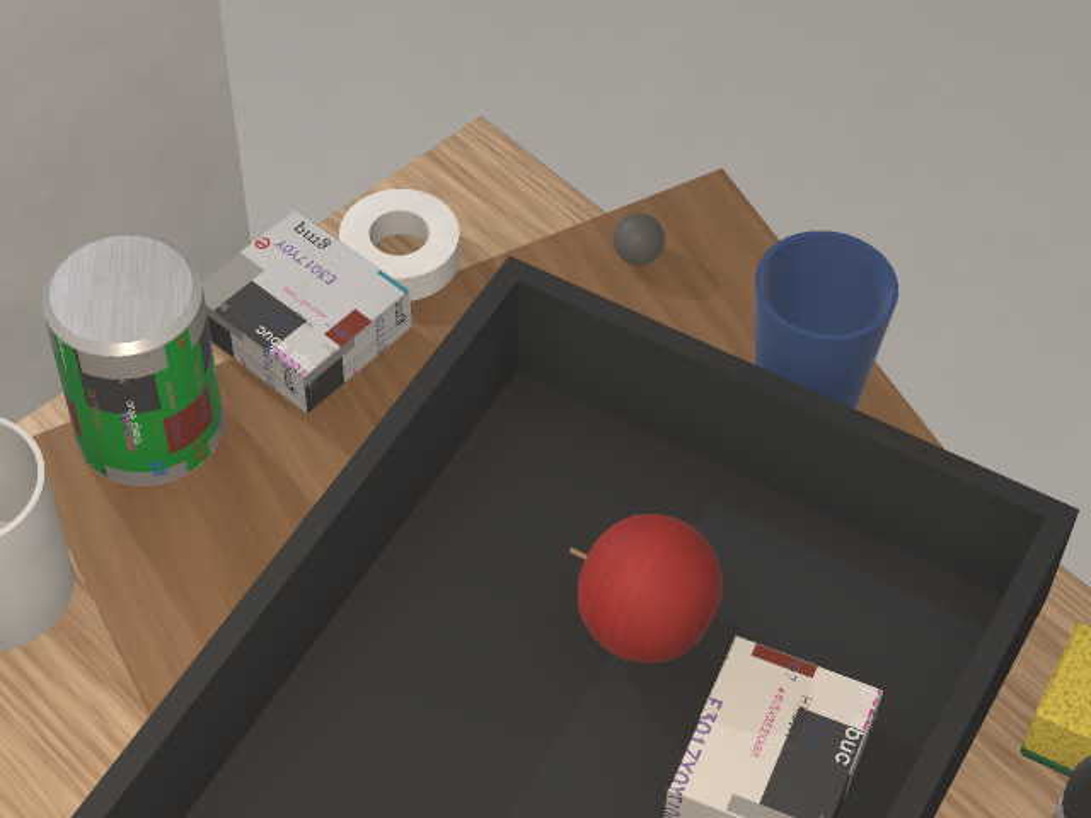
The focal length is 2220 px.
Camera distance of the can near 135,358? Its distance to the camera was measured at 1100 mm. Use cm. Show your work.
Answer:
Depth = 110.0 cm (as stated)
No estimate is needed, so the answer is 110.0 cm.
